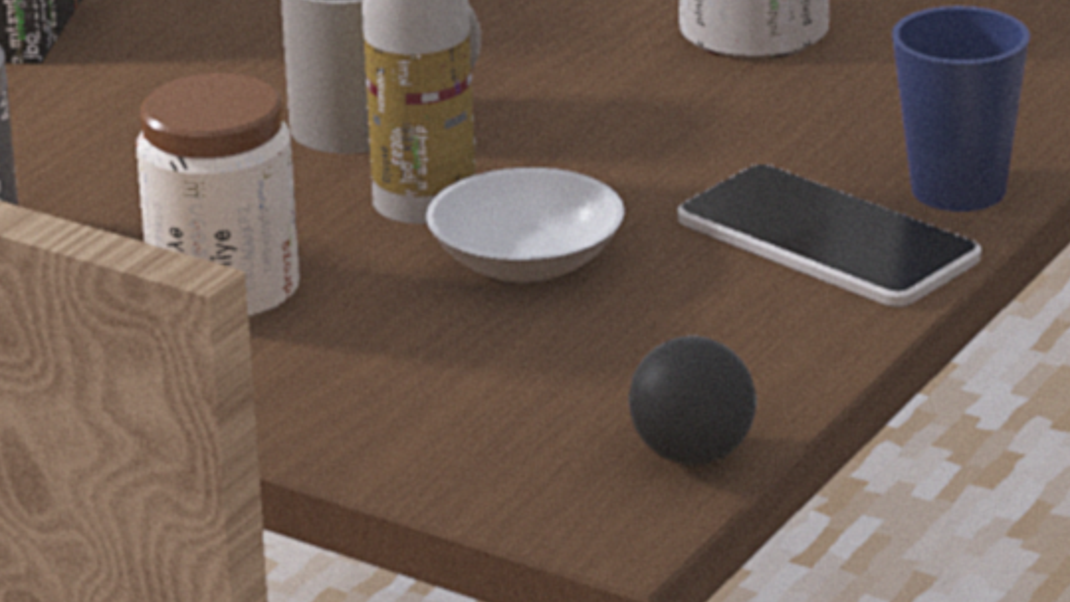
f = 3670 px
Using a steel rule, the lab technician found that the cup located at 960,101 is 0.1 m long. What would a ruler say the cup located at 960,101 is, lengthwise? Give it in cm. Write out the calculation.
Physical size = 10.0 cm (your figure)
So the length is 10.0 cm.
